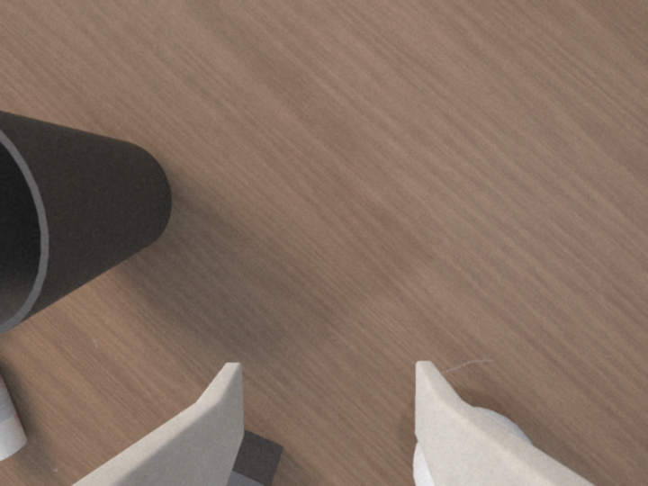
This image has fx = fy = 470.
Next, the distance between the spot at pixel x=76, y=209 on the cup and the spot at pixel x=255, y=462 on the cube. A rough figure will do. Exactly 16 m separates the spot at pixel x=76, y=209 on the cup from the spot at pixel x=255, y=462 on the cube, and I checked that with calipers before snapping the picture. About 16 centimeters, going by the photo. Is 16 m a typo?
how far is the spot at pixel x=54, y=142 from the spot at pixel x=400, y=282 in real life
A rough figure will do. Roughly 16 centimeters.
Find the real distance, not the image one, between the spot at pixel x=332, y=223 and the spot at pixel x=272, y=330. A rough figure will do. Roughly 7 centimeters.
